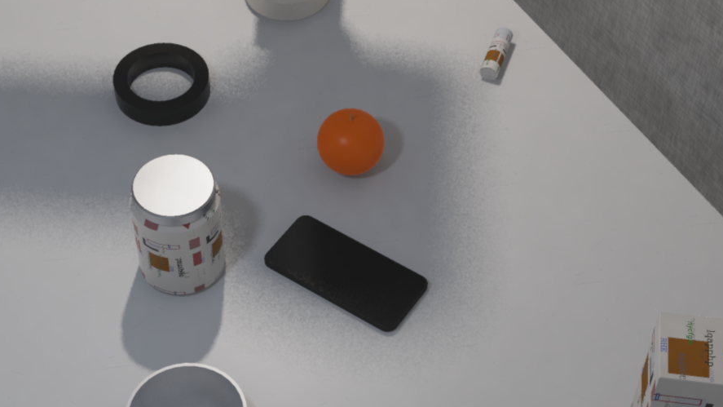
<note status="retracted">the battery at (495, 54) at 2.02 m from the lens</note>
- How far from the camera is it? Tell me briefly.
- 1.73 m, roughly.
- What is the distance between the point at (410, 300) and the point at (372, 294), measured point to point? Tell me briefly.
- My estimate is 0.04 m.
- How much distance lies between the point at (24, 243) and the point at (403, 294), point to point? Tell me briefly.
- Somewhere around 0.4 m.
